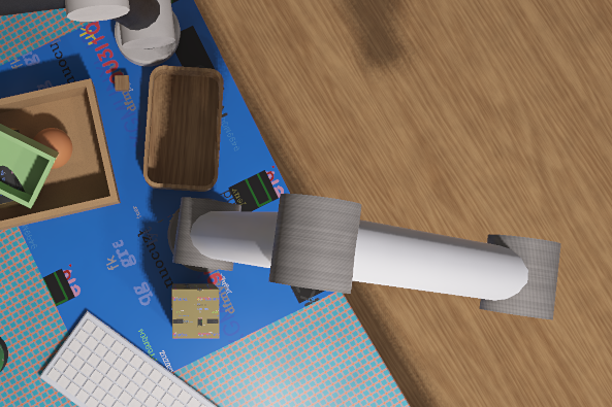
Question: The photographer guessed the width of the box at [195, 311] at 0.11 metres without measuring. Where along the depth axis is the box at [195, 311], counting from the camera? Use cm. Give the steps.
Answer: Physical size ~ 6.5 cm
Edges: (172, 311), (218, 311)
Size in the image = 218 - 172 = 46 px
Focal length ~ 970 px
Depth = focal length * physical size / size in the image = 970 * 6.5 / 46 = 137.1 cm
